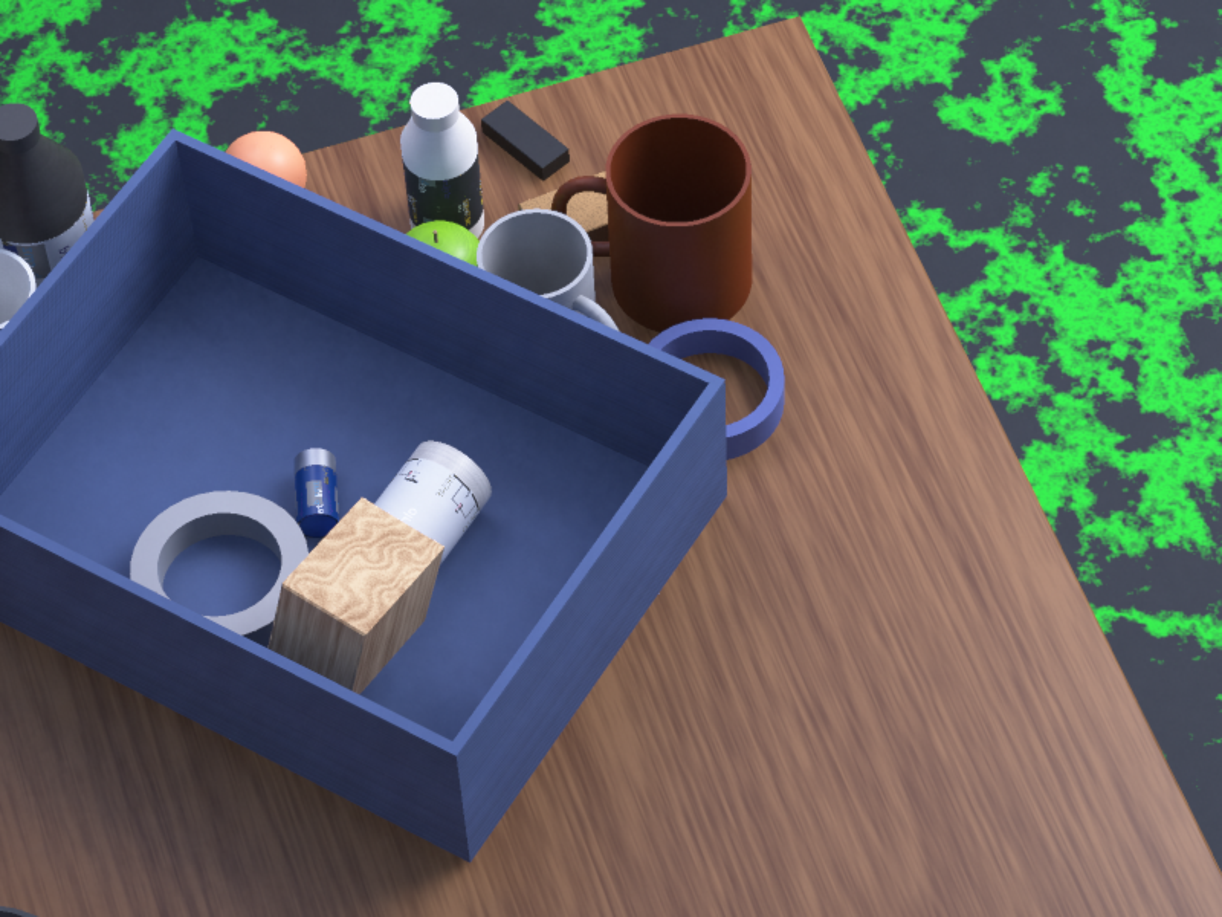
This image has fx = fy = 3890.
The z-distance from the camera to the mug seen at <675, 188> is 2.5 m.
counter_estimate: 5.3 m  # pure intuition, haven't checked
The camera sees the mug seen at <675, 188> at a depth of 2.5 m.
